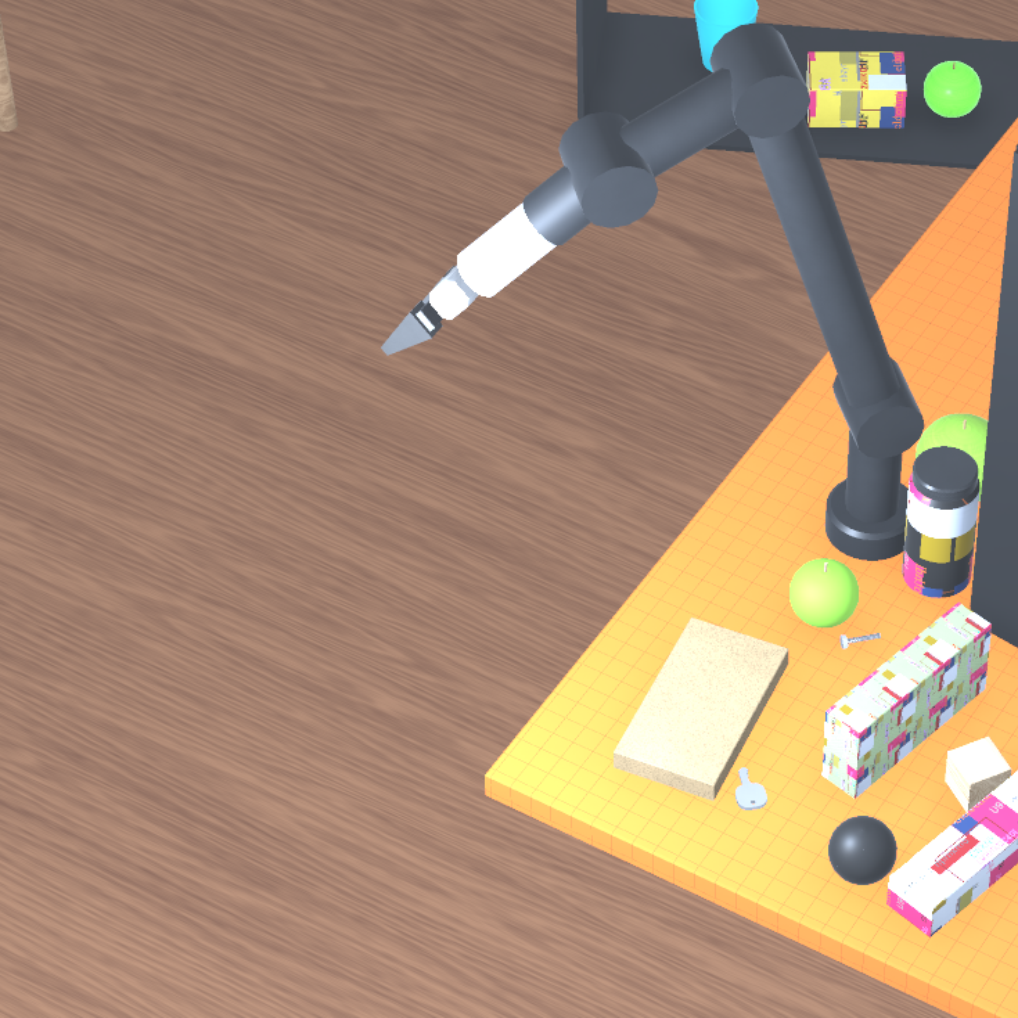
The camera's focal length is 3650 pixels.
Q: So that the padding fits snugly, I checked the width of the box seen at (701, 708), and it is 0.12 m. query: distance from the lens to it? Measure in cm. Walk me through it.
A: True span = 12.0 cm (given)
Endpoints: (654, 682), (748, 733)
Apparent span = √((748 - 654)² + (733 - 682)²) = 107 px
Distance = focal length · true span / apparent span = 3650 · 12.0 / 107 = 409.3 cm
